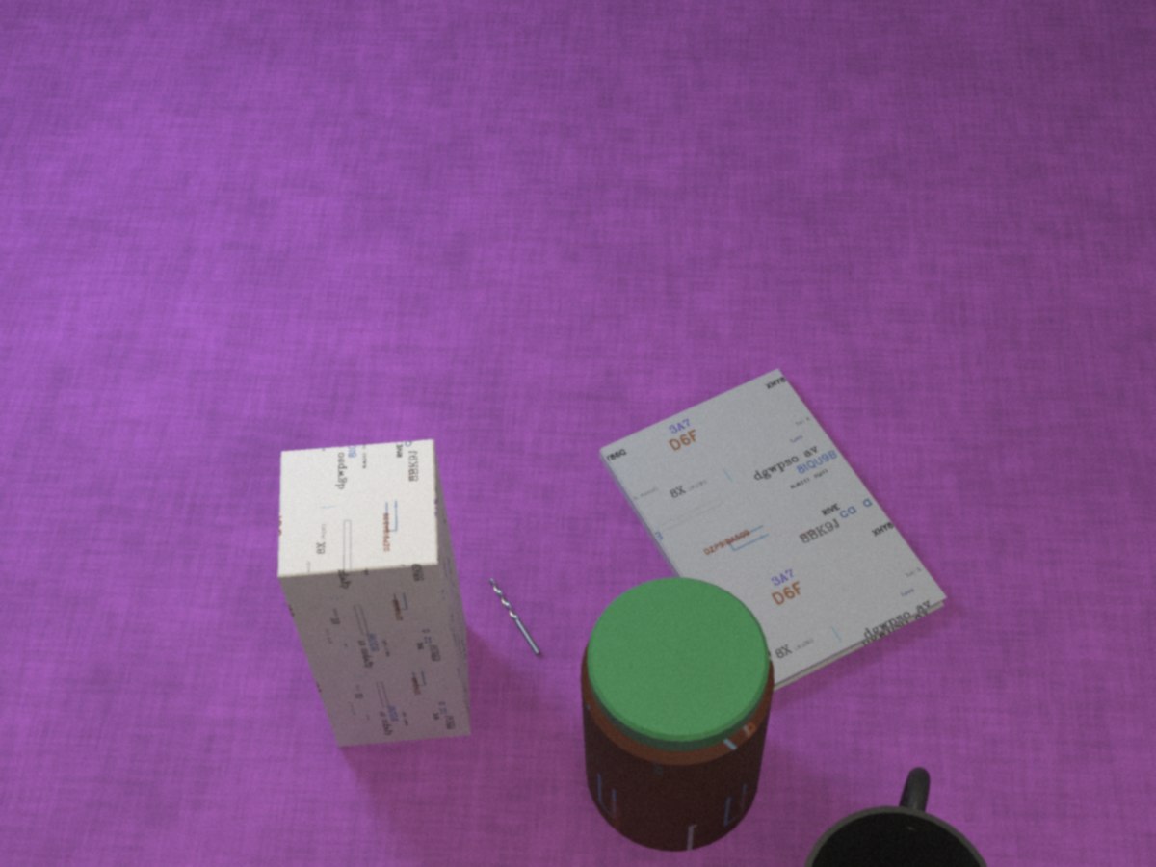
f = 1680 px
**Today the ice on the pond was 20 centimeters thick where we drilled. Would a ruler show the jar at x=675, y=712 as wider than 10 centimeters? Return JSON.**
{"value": false}

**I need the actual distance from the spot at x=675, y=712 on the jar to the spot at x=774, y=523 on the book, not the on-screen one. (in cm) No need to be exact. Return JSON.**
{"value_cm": 22}

